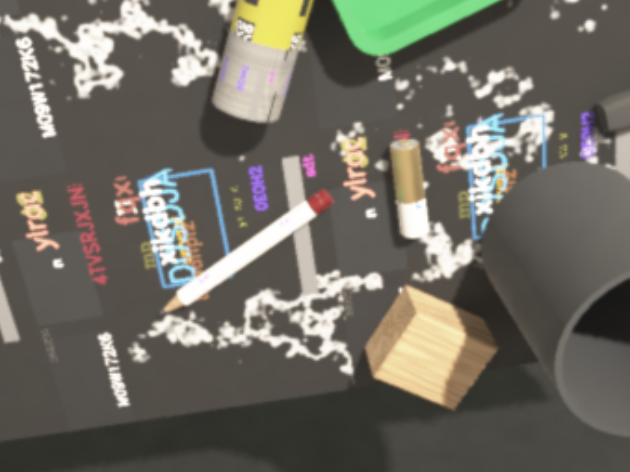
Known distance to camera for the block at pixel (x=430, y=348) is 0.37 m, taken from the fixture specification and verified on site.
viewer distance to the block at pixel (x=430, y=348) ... 0.37 m.
